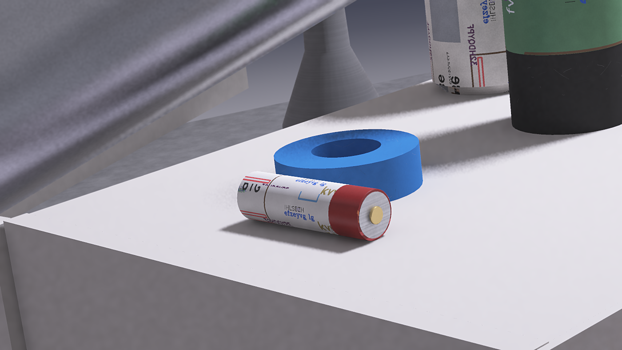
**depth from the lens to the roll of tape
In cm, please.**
59.9 centimeters

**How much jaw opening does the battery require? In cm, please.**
2.1 centimeters

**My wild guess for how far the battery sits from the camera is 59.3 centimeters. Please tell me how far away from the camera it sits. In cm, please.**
56.2 centimeters

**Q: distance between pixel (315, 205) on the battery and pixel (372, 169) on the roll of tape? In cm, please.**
4.6 centimeters

